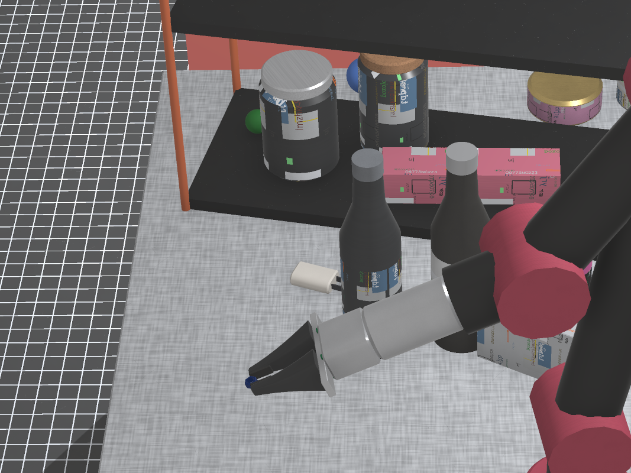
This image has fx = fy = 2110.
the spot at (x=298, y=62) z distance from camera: 2.26 m
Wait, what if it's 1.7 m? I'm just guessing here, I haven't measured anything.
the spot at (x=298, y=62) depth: 2.26 m
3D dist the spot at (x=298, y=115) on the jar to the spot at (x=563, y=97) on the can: 0.32 m
